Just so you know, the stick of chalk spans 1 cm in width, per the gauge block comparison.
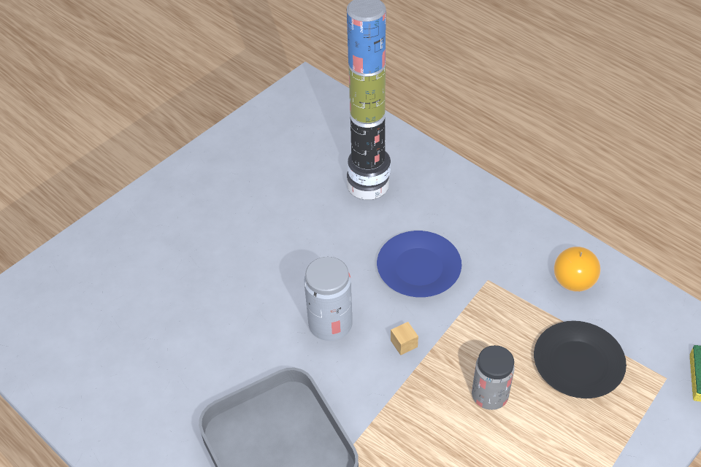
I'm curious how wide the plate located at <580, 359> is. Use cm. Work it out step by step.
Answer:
Depth ≈ 161.8 cm
Edge pixels: (534, 359), (625, 359)
Size in the image = 625 - 534 = 91 px
Focal length ≈ 940 px
Physical size = depth × size in the image / focal length = 161.8 × 91 / 940 = 15.7 cm
